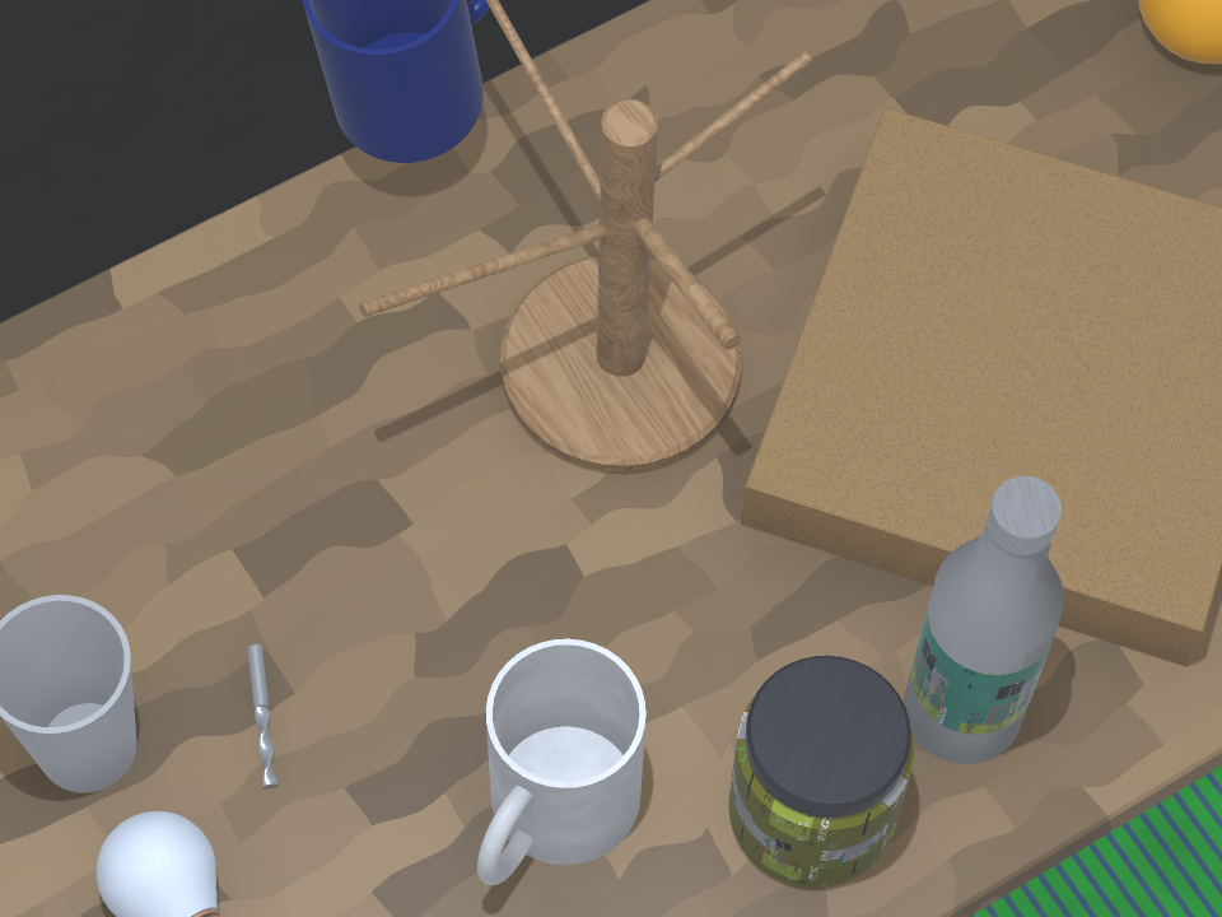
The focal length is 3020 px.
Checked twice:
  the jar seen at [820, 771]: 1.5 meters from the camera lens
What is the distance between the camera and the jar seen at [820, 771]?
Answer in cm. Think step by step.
Depth = 150.0 cm (as stated)
No estimate is needed, so the answer is 150.0 cm.
